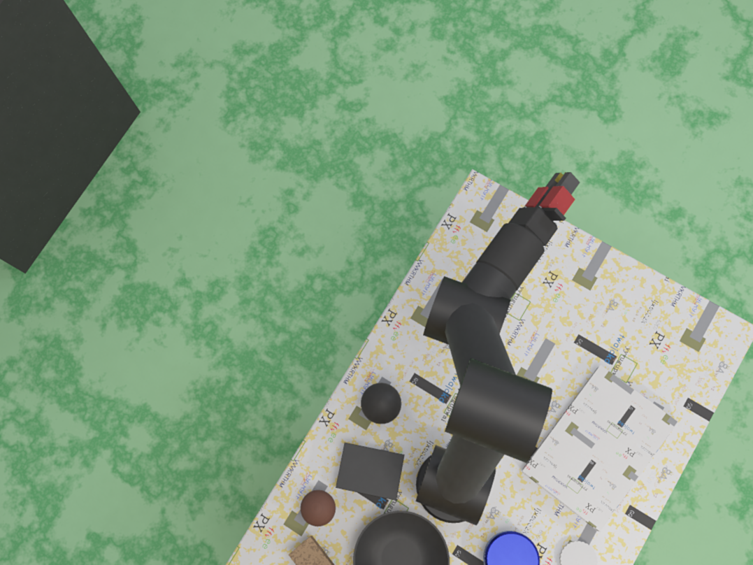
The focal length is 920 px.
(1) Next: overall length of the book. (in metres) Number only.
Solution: 0.22
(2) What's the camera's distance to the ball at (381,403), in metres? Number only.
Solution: 1.47
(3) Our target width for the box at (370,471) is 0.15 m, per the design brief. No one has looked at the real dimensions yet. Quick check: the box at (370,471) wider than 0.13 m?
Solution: No.
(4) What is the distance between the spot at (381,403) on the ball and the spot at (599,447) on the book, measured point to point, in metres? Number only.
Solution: 0.35
